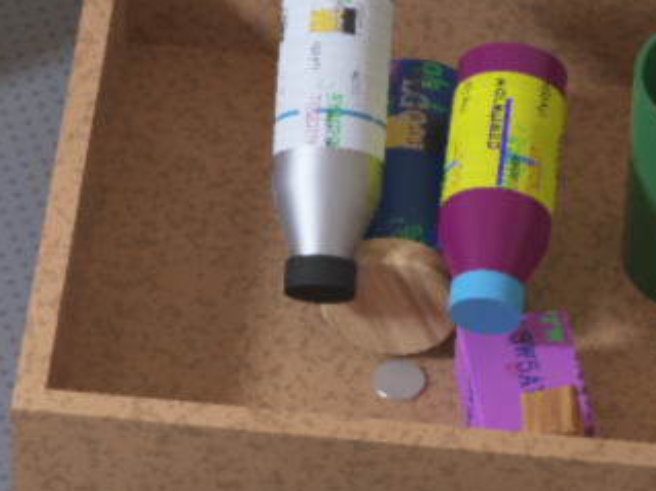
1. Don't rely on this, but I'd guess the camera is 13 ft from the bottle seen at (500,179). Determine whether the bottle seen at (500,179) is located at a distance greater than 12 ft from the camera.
No
